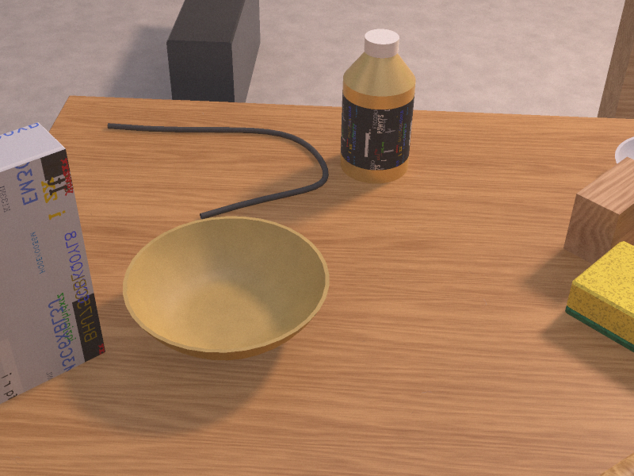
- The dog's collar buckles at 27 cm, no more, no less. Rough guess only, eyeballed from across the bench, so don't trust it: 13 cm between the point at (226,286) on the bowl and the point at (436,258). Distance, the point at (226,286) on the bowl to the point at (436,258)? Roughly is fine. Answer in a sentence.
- The vector from the point at (226,286) on the bowl to the point at (436,258) has a length of 18 cm.
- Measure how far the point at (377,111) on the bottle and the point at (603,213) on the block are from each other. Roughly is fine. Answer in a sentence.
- The 3D distance between the point at (377,111) on the bottle and the point at (603,213) on the block comes to 21 cm.
